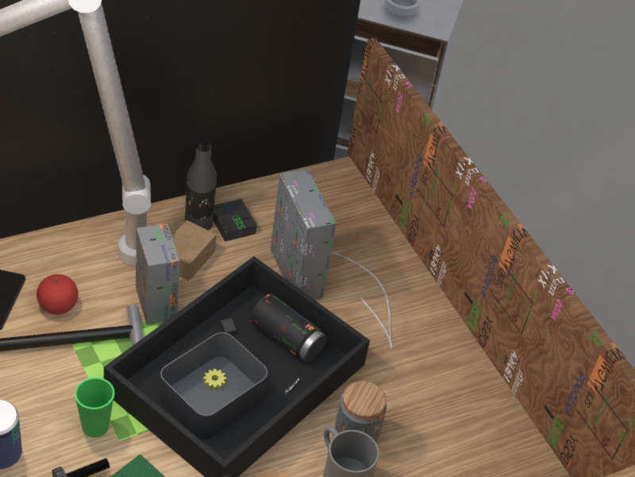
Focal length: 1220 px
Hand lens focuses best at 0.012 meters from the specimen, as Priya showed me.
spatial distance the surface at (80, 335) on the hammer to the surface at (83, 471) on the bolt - 0.3 meters
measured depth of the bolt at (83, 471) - 2.09 meters
